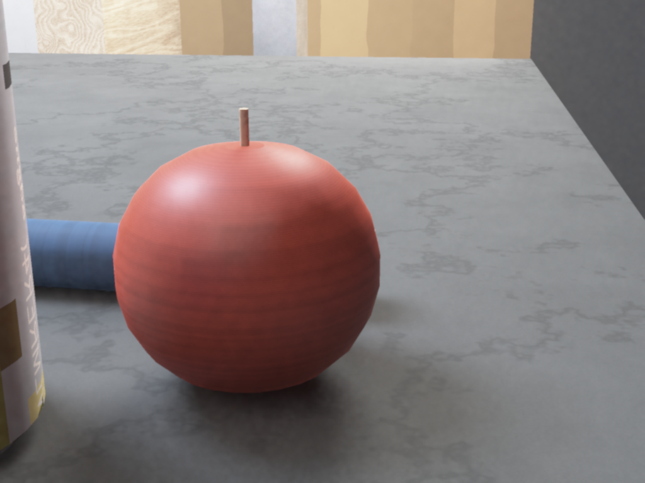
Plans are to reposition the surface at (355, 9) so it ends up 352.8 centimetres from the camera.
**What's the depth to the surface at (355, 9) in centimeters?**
~299.2 cm

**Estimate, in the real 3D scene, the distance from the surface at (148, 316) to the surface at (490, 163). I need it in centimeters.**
~33.2 cm

